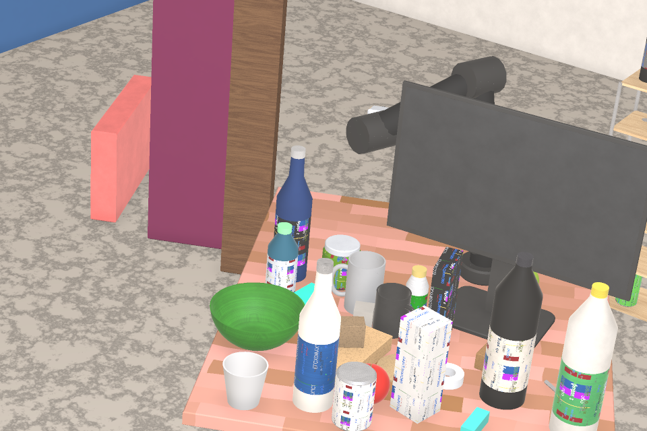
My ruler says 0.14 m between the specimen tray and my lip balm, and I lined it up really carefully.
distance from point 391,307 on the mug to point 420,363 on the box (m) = 0.29
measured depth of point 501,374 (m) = 2.65
